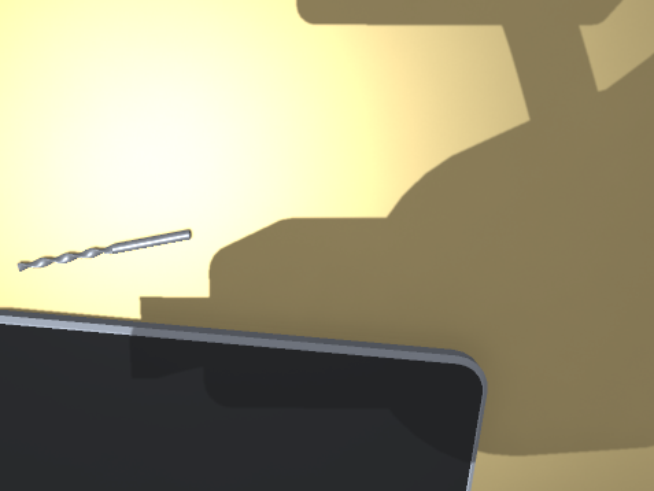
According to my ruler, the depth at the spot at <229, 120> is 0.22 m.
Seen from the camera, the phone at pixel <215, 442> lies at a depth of 0.24 m.
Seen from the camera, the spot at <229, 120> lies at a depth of 0.22 m.
